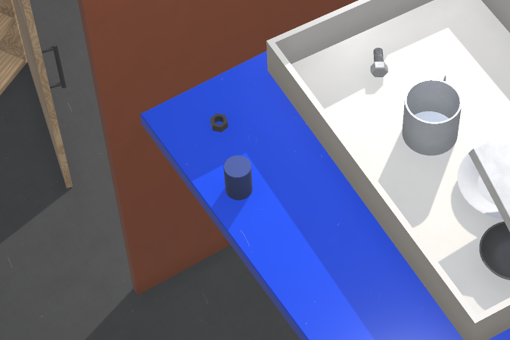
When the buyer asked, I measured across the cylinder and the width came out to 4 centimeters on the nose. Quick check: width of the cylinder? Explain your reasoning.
True span = 4.0 cm, as given
No estimate is needed, so the answer is 4.0 cm.
